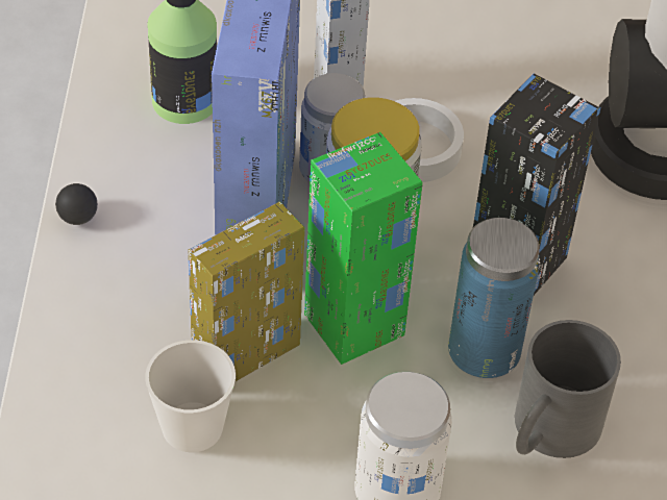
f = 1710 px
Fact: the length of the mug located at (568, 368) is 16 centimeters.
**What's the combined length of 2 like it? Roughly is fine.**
32 centimeters

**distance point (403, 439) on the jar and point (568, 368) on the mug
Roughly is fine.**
About 31 centimeters

